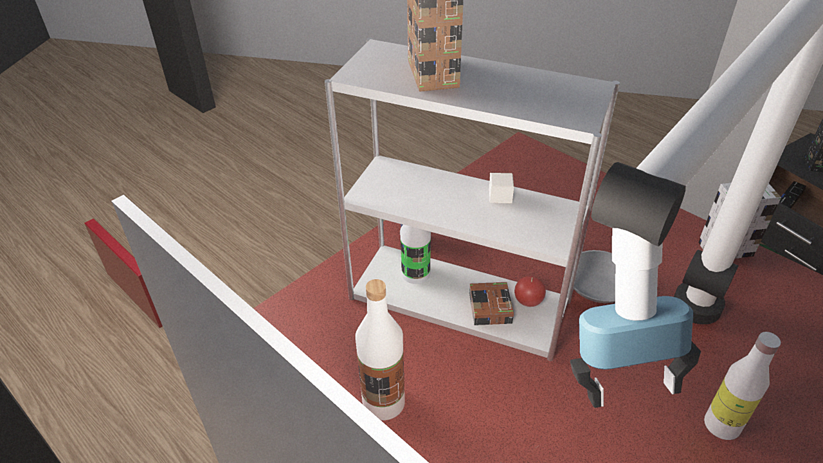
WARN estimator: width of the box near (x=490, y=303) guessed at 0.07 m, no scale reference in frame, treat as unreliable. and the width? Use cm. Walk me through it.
Distance: about 128.4 cm
Edges: (470, 304), (511, 302)
Span in the image = sqrt((511 - 470)^2 + (304 - 302)^2) = 41 px
Focal length: about 660 px
Real span = distance * span in the image / focal length = 128.4 * 41 / 660 = 8.0 cm
